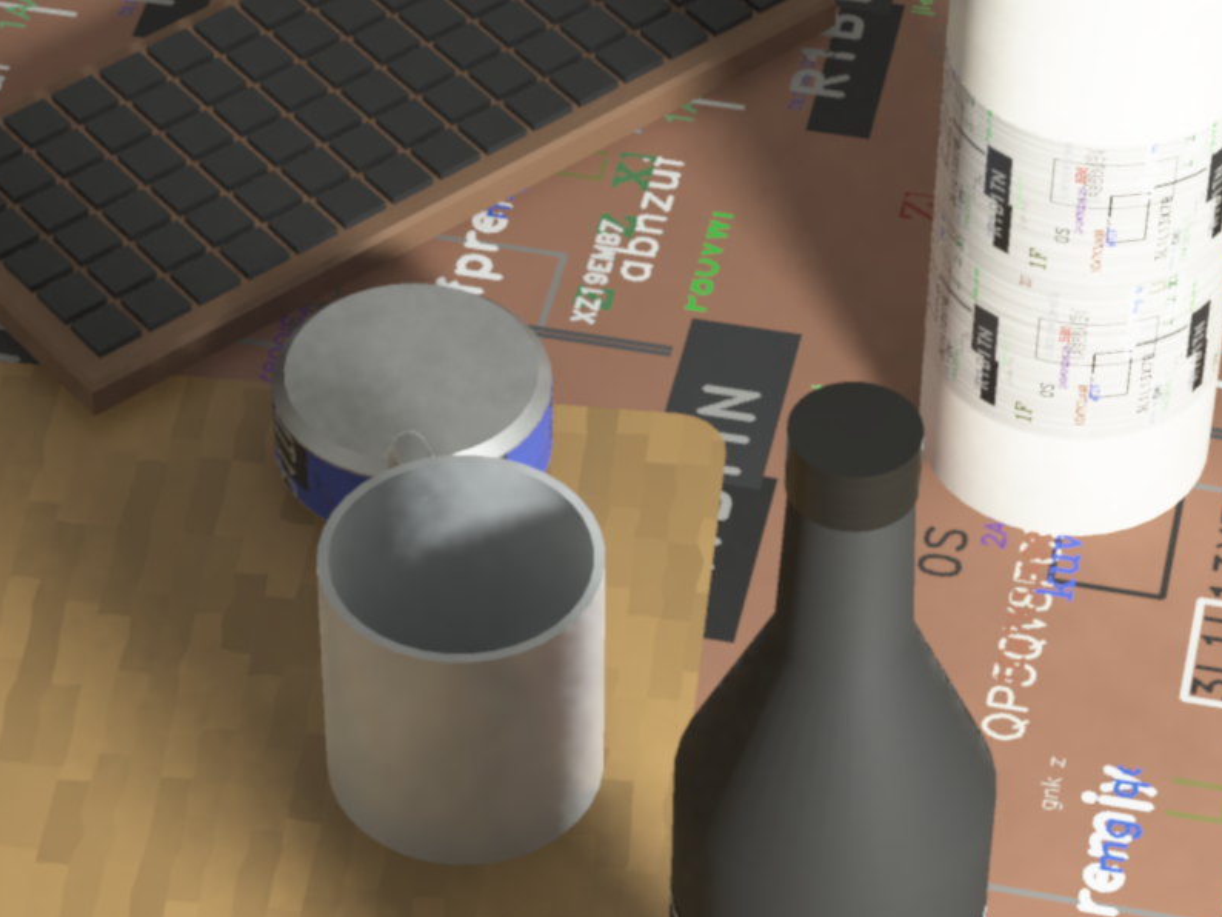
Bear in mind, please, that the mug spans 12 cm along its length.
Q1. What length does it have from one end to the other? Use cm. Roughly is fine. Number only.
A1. 12

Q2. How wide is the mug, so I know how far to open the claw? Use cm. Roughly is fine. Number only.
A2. 8

